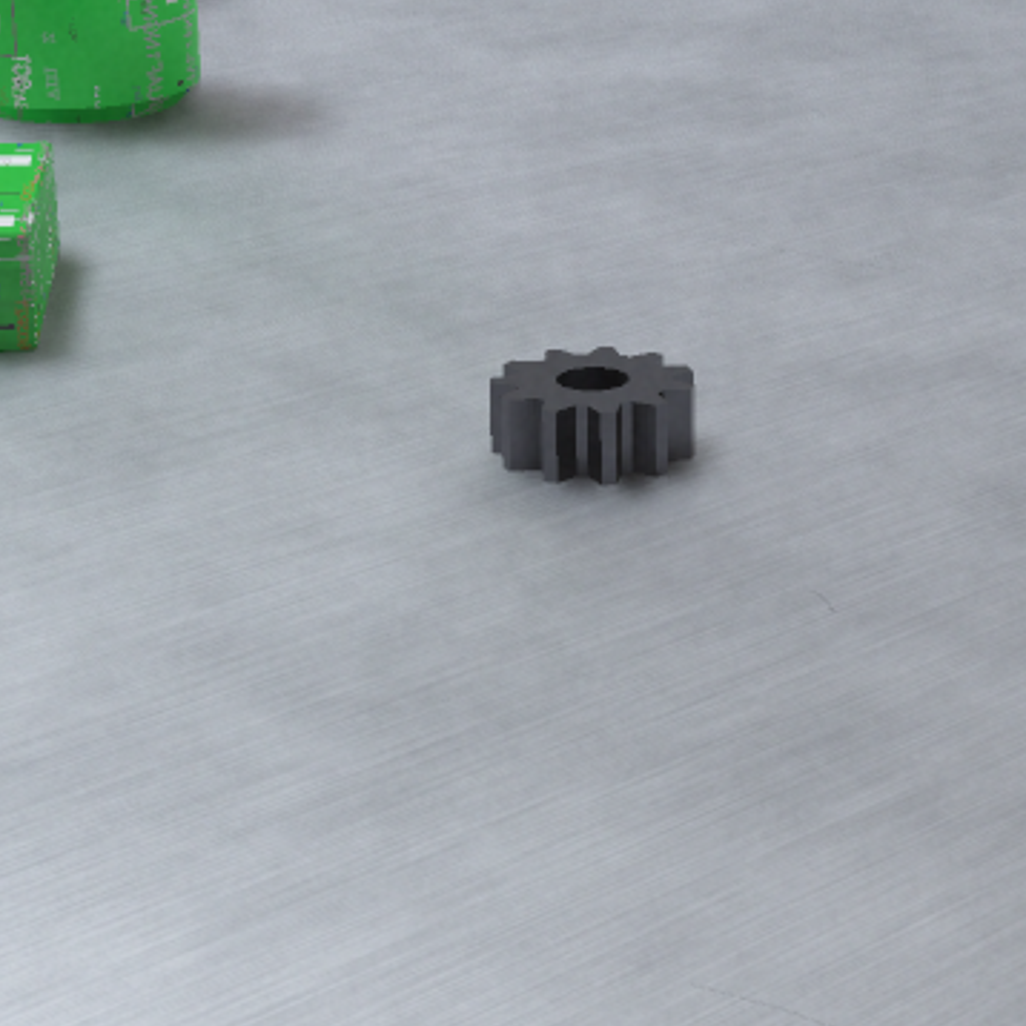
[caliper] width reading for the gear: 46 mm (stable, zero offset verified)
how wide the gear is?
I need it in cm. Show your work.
True size = 4.6 cm, as given
No estimate is needed, so the answer is 4.6 cm.
